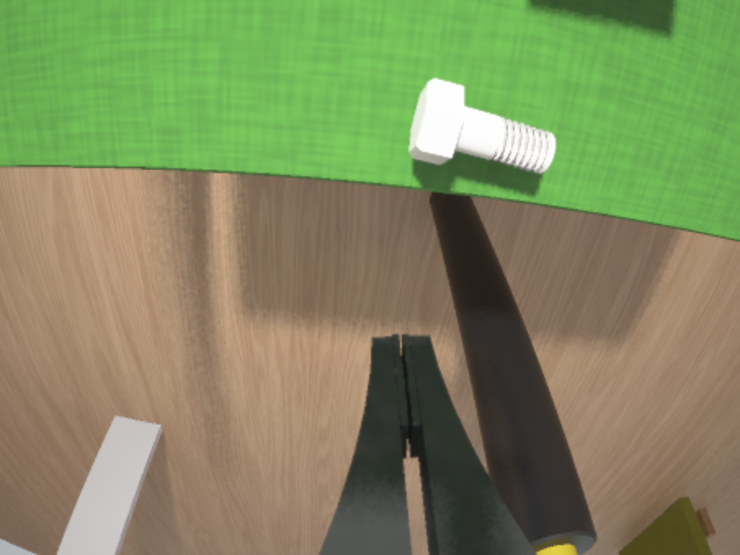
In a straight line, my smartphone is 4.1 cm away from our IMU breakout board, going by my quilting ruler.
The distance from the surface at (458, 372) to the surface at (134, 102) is 121.7 cm.
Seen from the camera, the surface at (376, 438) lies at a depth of 10.6 cm.
